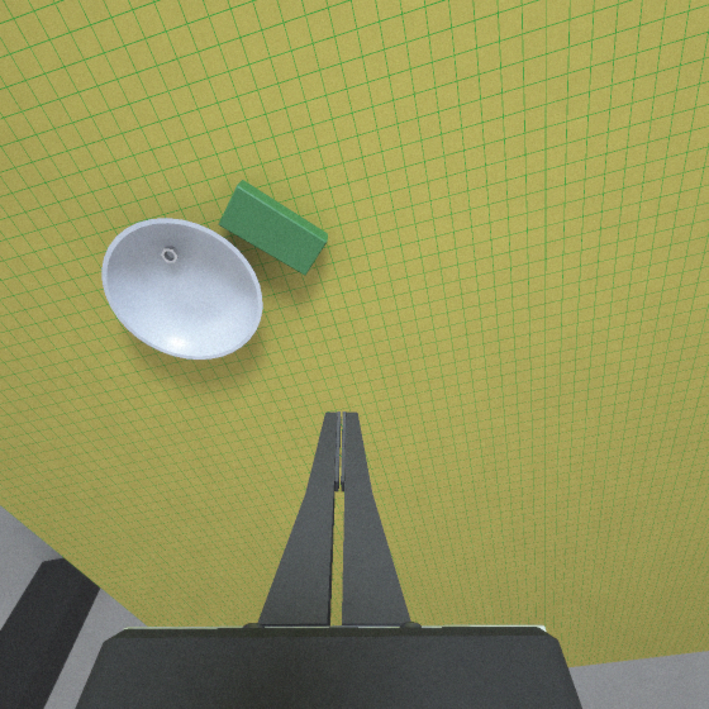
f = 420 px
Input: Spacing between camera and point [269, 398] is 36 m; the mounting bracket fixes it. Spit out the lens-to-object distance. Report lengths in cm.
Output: 36 m can't be right. It looks like about 36.2 centimeters.
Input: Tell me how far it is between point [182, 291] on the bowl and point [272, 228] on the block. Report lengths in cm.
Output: 8.8 centimeters
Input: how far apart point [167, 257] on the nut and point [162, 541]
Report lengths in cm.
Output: 35.9 centimeters
